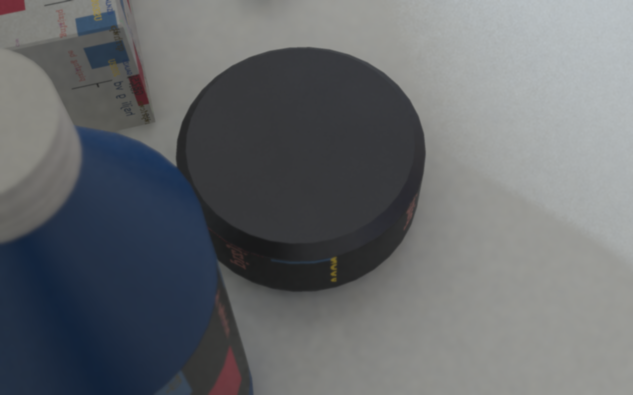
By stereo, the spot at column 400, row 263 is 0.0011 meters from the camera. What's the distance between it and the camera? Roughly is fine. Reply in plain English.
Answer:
0.0011 meters can't be right. It looks like about 0.3 meters.
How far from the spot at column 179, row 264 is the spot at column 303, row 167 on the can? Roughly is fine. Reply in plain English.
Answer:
They're about 0.12 meters apart.
